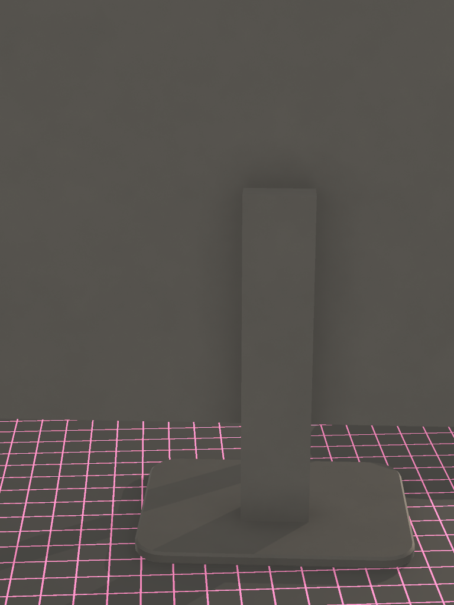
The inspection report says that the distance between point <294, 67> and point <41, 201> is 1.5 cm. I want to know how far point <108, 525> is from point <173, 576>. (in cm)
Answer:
approximately 9.7 cm
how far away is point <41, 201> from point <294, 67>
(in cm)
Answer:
I think there's been a mix-up: it looks like 21.9 cm, not 1.5 cm.
